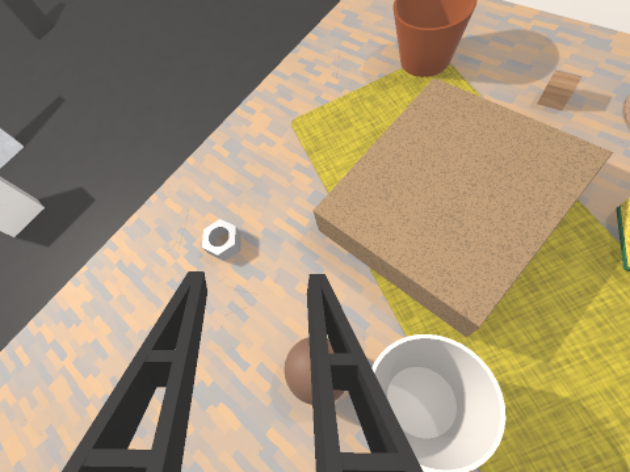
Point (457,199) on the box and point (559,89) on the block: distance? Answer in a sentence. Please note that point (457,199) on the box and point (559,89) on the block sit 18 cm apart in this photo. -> It comes to 18 cm.
